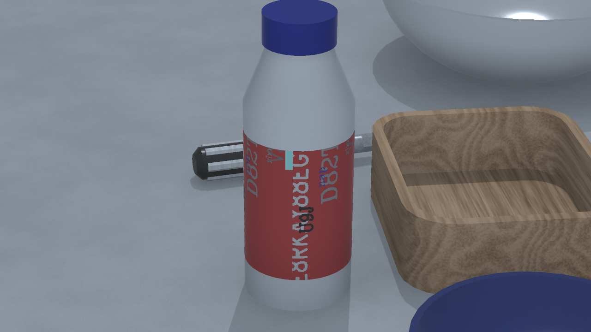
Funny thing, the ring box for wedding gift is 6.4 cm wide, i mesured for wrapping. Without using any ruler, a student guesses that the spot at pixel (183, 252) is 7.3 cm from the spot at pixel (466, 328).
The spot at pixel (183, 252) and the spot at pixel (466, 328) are 14 cm apart.
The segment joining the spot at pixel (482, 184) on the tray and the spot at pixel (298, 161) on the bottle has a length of 15.9 cm.
